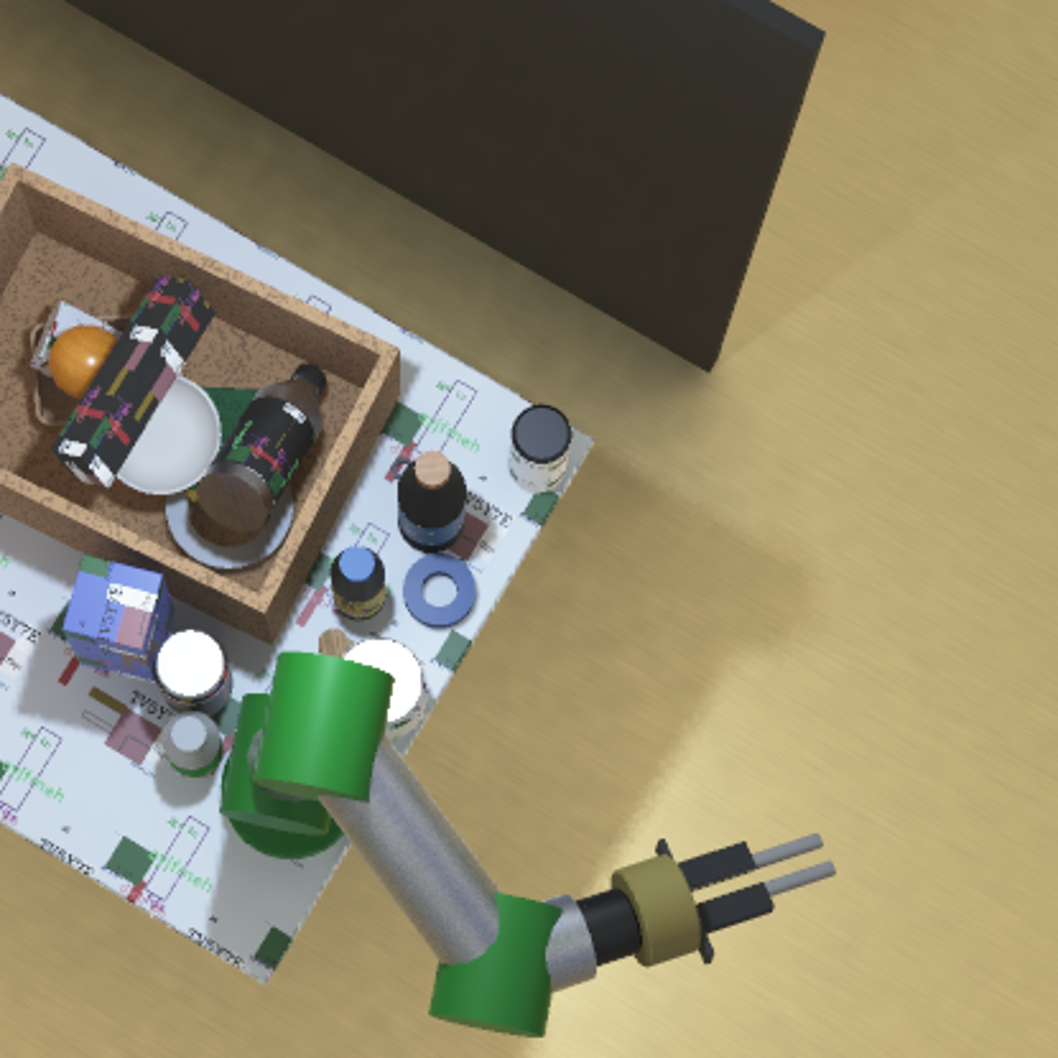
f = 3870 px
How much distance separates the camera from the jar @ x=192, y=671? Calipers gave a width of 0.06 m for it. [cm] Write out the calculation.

True size ≈ 6.0 cm, as given
Edge pixels: (156, 673), (230, 673)
Apparent size = 230 - 156 = 74 px
Distance from the camera = focal length × true size / apparent size = 3870 × 6.0 / 74 = 313.8 cm
